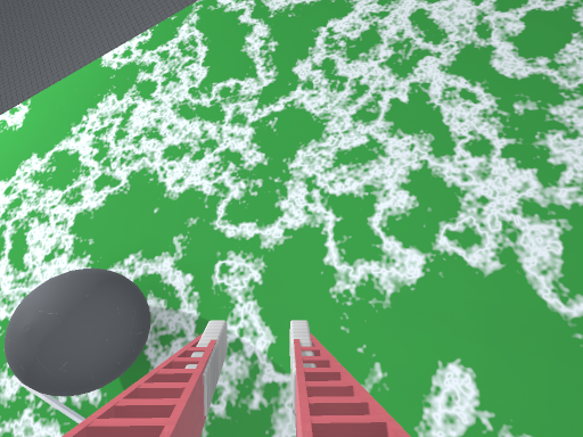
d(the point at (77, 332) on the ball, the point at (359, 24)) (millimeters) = 287
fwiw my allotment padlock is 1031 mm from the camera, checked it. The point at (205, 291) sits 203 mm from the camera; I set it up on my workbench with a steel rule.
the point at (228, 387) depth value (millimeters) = 181
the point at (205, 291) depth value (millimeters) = 203
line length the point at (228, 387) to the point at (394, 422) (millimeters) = 132
